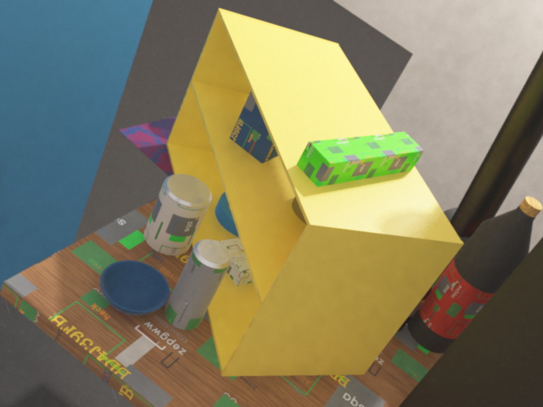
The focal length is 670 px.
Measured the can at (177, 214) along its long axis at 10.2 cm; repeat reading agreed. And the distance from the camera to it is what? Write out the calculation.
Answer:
True size = 10.2 cm (given)
Edges: (162, 253), (193, 176)
Apparent size = √((193 − 162)² + (253 − 176)²) = 83 px
Depth = focal length × true size / apparent size = 670 × 10.2 / 83 = 82.3 cm
